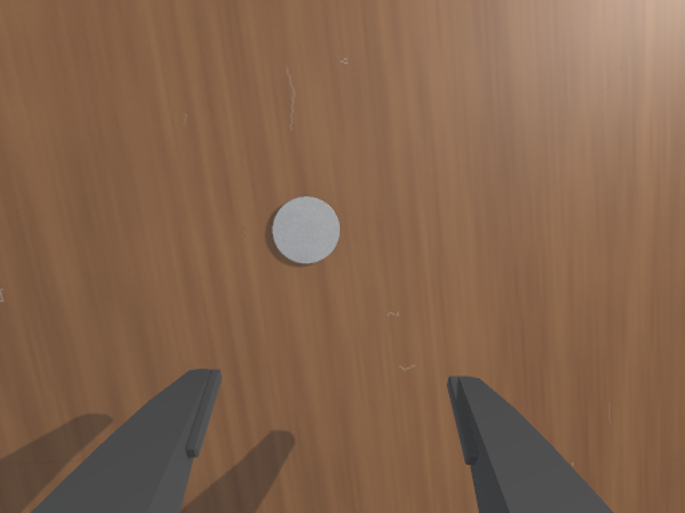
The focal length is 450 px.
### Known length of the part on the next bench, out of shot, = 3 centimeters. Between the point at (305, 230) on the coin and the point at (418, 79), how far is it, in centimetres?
6 centimeters.

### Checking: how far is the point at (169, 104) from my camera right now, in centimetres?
13.7 centimeters.

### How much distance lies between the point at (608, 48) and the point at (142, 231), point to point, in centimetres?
16.4 centimeters.

